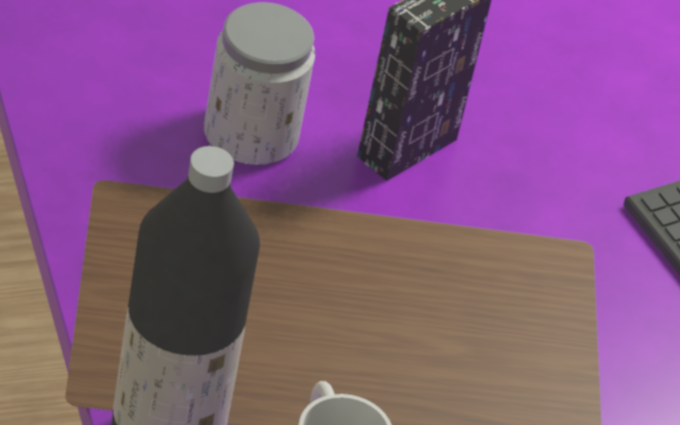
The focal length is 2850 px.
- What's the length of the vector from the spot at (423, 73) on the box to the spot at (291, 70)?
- Approx. 0.11 m.
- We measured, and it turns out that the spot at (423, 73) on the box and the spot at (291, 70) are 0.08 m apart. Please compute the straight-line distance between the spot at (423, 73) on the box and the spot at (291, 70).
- 0.08 m.
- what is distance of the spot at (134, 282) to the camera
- Approx. 1.49 m.
